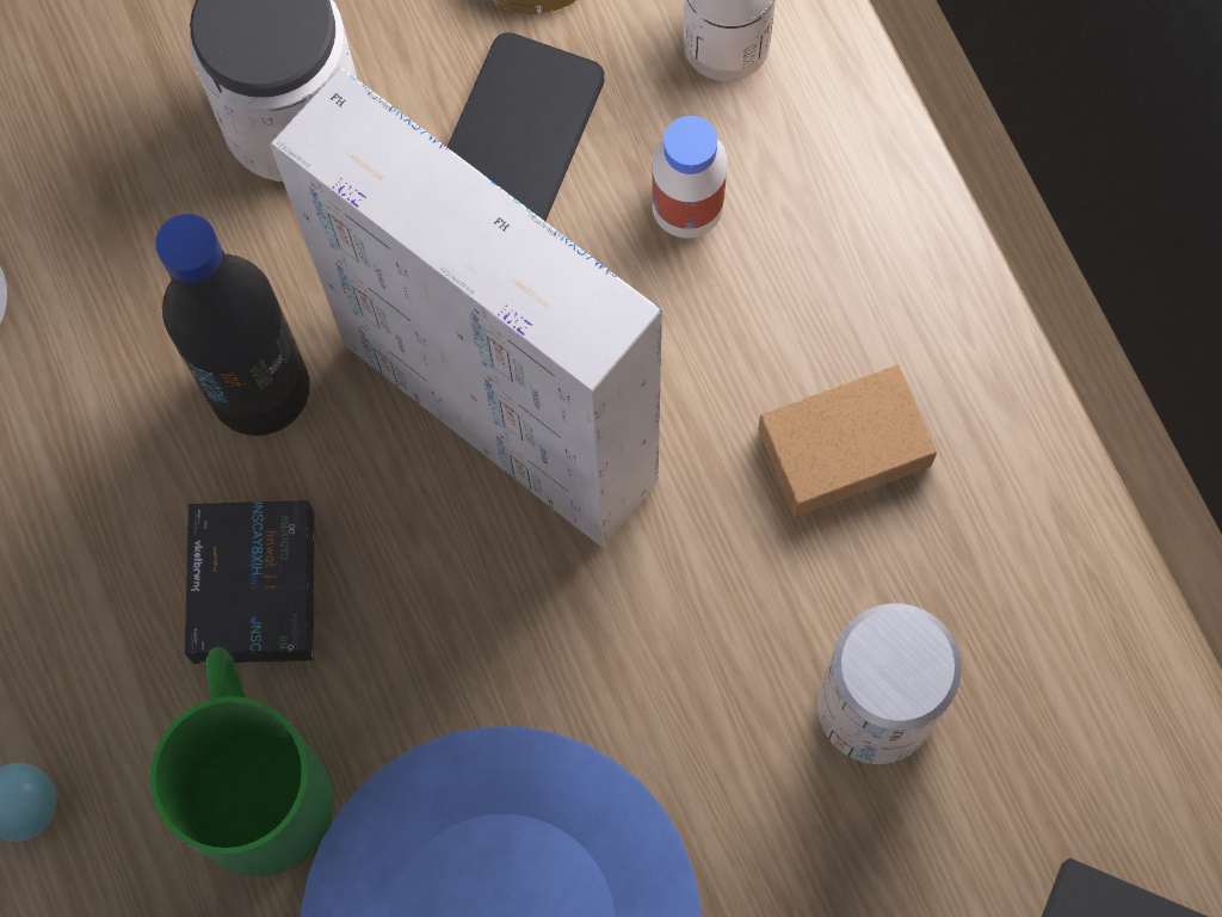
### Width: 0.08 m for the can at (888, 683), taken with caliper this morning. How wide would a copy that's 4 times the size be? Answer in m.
0.32 m

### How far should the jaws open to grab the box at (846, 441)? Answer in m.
about 0.08 m

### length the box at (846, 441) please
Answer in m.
about 0.11 m

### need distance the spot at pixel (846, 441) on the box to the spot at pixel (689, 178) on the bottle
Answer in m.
about 0.22 m

